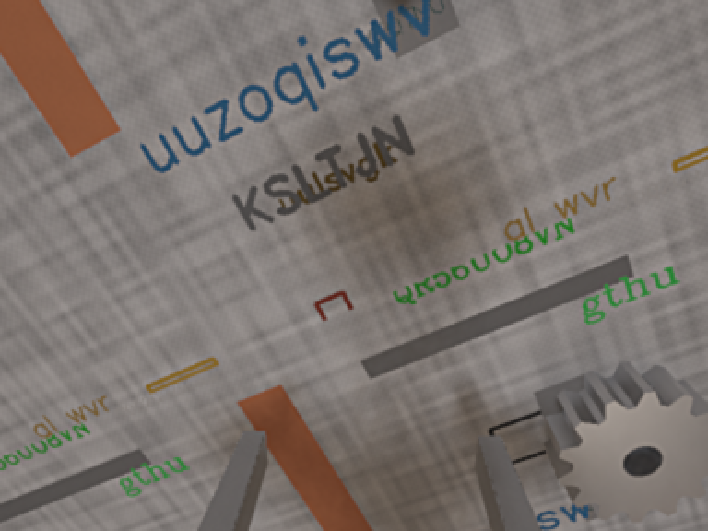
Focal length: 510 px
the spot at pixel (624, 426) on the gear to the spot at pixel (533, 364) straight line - 0.035 m
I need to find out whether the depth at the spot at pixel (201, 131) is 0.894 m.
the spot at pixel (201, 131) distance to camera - 0.161 m
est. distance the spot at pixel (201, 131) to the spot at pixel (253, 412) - 0.104 m
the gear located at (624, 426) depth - 0.169 m
